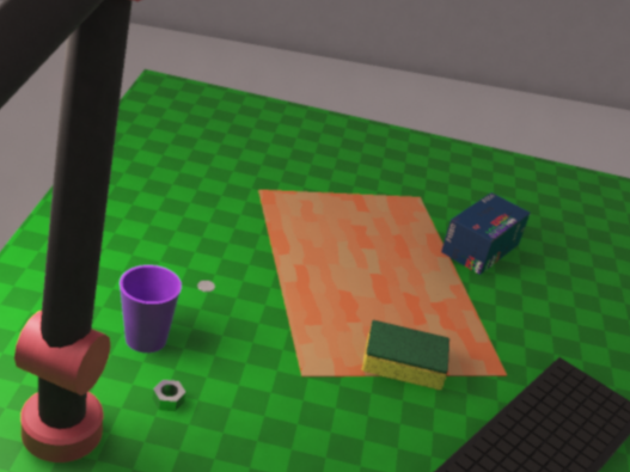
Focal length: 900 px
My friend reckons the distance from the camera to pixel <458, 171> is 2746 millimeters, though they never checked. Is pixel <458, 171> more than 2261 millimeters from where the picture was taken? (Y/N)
N.
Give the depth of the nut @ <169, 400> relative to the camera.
1026 millimeters.
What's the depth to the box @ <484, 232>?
1341 millimeters.
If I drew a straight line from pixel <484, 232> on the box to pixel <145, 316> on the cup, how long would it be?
541 millimeters.
